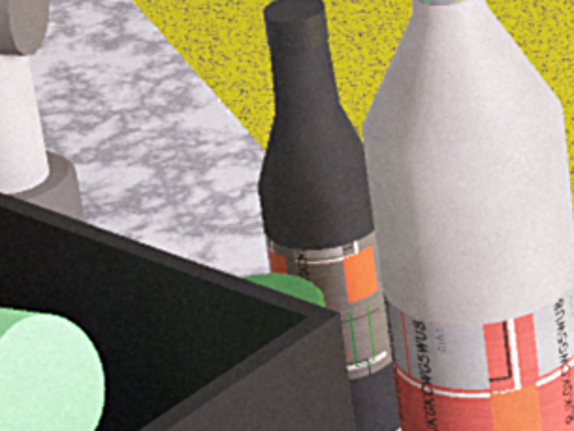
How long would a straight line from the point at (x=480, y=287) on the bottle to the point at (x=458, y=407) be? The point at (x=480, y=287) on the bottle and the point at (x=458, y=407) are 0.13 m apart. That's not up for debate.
0.13 m
